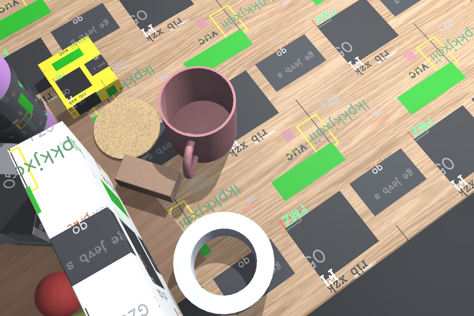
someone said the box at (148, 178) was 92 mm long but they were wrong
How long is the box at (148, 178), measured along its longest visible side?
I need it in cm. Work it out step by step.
Distance ≈ 64.7 cm
Edge pixels: (118, 168), (178, 187)
Apparent size = √((178 − 118)² + (187 − 168)²) = 63 px
Focal length ≈ 520 px
Physical size = distance × apparent size ÷ focal length = 64.7 × 63 ÷ 520 = 7.8 cm
